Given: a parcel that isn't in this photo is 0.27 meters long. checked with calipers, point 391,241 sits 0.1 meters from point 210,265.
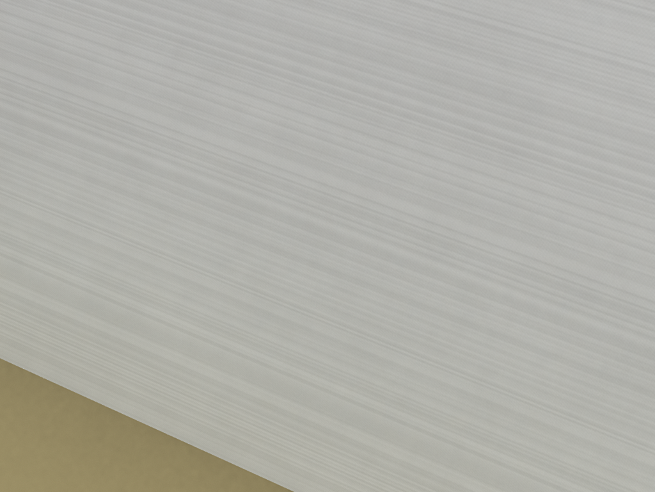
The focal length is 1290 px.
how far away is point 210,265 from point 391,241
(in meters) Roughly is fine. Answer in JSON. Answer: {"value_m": 0.1}
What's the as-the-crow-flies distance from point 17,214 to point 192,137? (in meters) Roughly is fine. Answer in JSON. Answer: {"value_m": 0.12}
